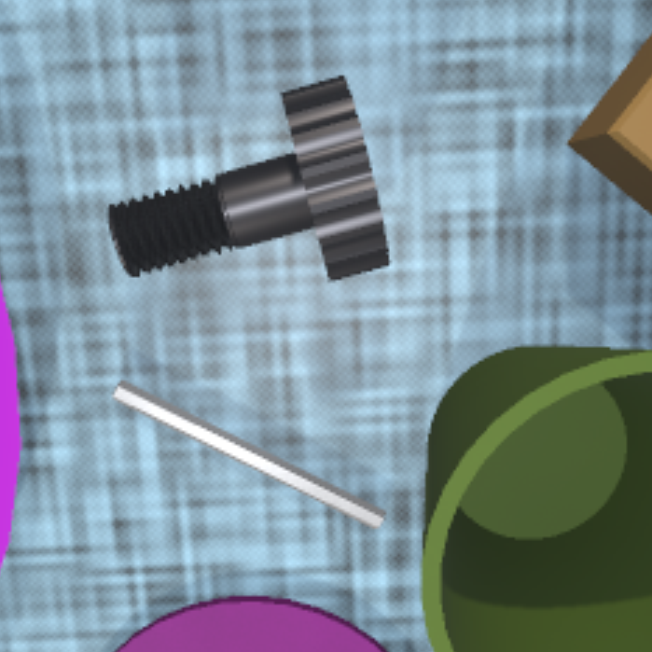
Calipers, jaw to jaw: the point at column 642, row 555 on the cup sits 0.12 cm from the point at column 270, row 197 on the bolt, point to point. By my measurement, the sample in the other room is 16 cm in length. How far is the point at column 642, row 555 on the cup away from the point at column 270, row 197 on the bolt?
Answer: Roughly 10.9 cm. The 0.12 cm figure must have the wrong number or unit.
